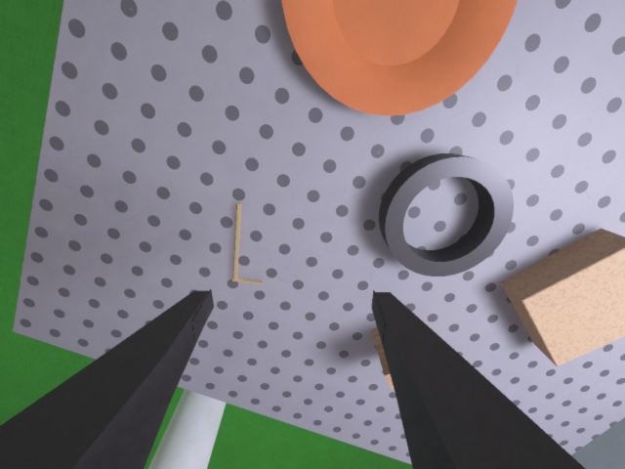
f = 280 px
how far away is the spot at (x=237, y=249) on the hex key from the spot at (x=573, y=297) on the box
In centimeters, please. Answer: 31.2 centimetres
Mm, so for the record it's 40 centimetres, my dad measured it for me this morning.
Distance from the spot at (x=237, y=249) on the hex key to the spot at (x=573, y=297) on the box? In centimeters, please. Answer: 40 centimetres
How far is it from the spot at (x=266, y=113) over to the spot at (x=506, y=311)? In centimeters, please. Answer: 40.2 centimetres
